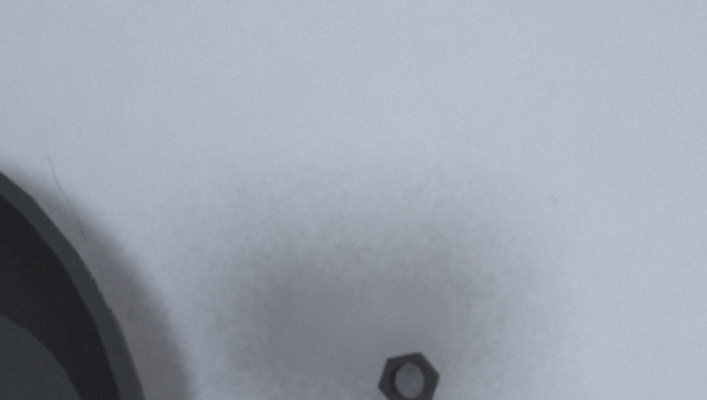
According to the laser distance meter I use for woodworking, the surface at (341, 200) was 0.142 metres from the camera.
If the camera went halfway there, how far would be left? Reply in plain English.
Going by the figure you gave, it's 0.071 metres.
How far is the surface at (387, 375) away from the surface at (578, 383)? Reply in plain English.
I get 0.028 metres.
